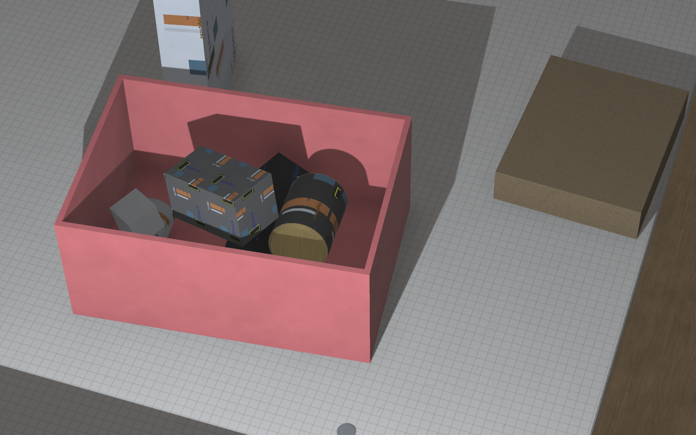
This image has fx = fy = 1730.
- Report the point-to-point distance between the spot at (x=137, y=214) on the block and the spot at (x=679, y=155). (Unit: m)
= 1.77
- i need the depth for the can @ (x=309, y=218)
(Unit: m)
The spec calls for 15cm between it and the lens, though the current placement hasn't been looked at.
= 2.07
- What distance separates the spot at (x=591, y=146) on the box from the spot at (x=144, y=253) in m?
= 0.62
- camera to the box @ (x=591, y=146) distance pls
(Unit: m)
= 2.28
